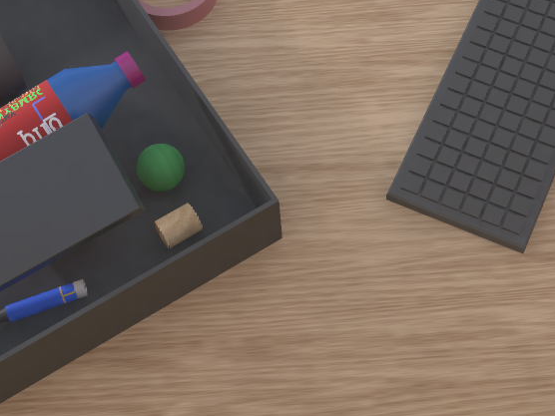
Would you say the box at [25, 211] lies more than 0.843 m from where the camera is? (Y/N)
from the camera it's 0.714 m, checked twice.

N

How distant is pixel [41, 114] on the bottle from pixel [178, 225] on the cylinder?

0.119 m

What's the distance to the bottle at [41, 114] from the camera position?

0.744 m

